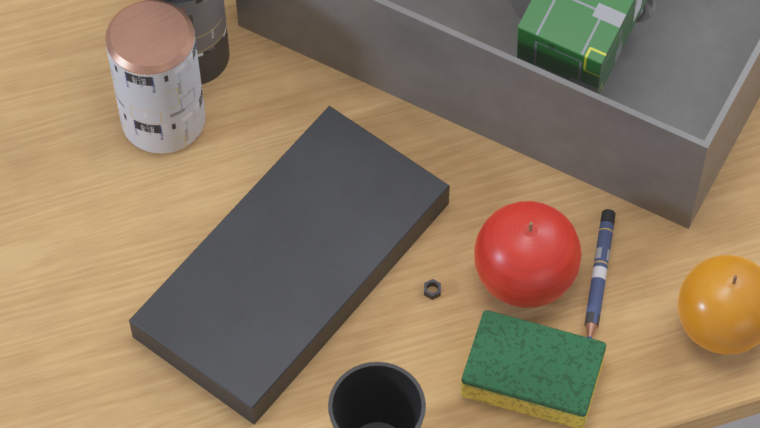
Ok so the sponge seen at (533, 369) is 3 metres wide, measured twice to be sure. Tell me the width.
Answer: I think there's been a mix-up: it looks like 0.07 metres, not 3 metres.
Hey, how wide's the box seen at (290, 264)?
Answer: 0.12 metres wide.
